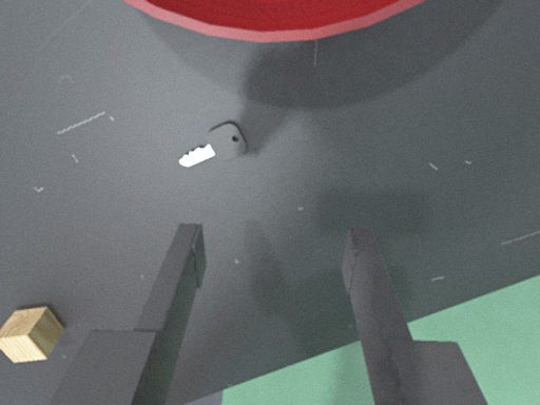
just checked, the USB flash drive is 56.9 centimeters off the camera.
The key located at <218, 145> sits 20.3 centimeters from the camera.
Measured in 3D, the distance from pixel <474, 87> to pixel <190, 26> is 15.6 centimeters.
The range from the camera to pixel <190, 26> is 11 centimeters.
